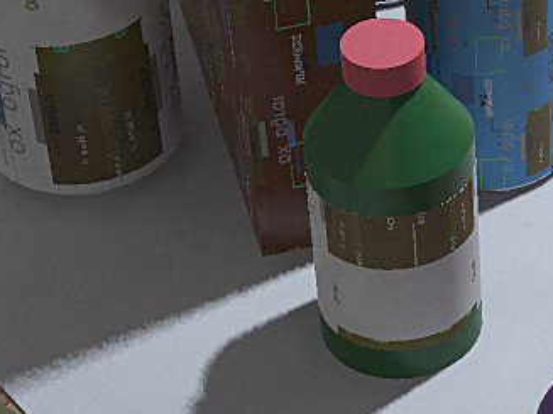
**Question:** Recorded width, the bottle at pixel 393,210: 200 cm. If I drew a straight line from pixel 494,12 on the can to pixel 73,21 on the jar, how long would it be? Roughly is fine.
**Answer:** 16 cm

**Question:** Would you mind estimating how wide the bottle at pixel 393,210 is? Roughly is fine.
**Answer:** That 200 cm doesn't fit this picture. I'd estimate 6 cm.

